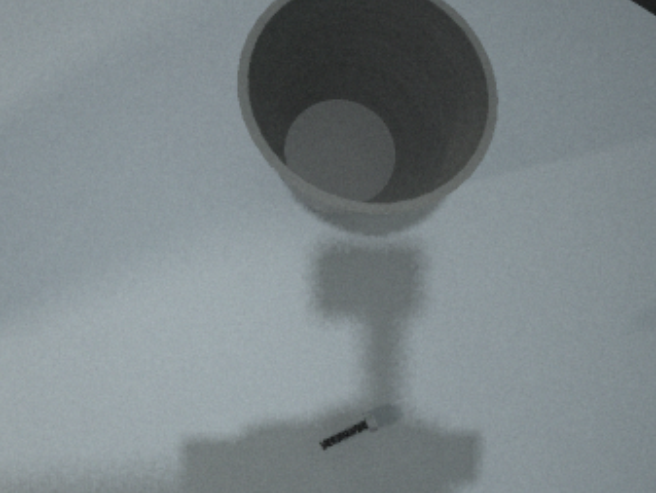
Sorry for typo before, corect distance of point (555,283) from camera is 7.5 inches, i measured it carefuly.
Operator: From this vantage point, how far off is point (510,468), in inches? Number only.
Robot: 7.2
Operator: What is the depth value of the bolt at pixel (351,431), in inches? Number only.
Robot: 6.9
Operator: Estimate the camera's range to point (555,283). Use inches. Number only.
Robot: 7.5
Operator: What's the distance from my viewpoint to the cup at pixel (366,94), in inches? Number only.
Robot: 7
